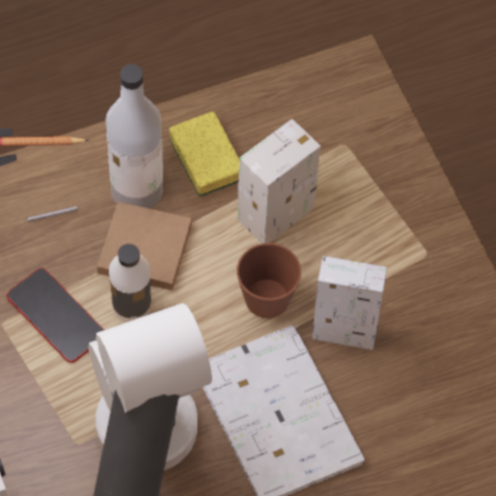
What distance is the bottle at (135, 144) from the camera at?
about 2.81 m

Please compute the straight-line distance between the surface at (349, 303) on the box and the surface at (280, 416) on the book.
about 0.18 m

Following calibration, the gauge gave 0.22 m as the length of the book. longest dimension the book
0.22 m

